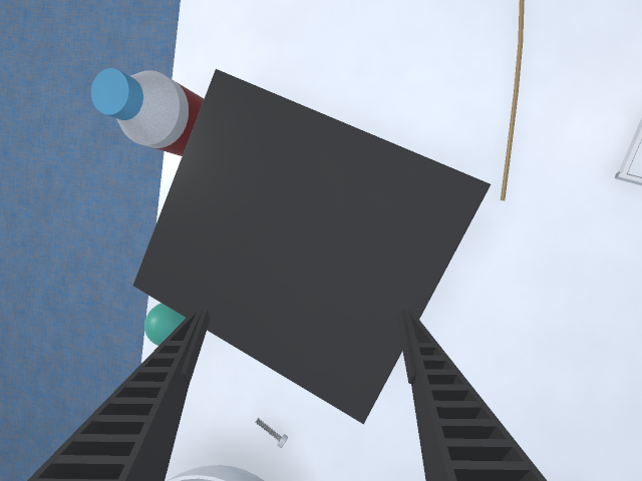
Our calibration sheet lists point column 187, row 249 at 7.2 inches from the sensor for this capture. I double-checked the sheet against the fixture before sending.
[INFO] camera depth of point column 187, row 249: 7.2 inches
